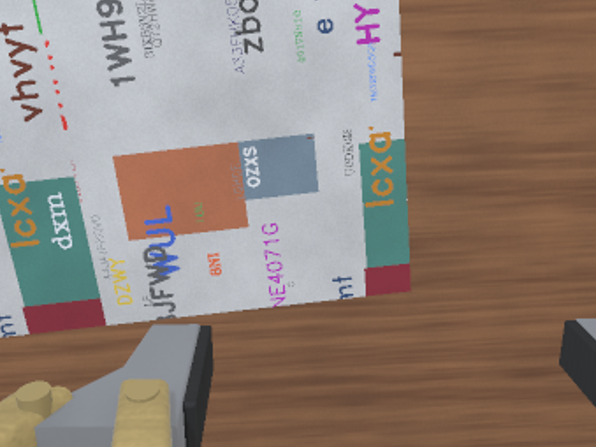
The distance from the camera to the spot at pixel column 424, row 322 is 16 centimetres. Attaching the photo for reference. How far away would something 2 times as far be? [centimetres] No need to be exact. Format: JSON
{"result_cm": 32}

